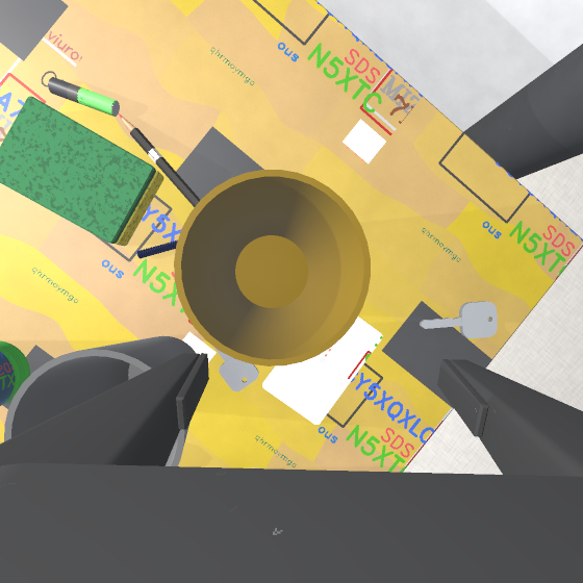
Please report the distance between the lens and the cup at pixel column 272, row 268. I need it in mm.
253 mm.
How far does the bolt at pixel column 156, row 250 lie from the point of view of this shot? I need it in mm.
243 mm.
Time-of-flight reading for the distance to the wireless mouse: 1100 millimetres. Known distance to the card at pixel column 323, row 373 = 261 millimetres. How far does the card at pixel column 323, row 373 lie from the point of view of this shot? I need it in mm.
261 mm.
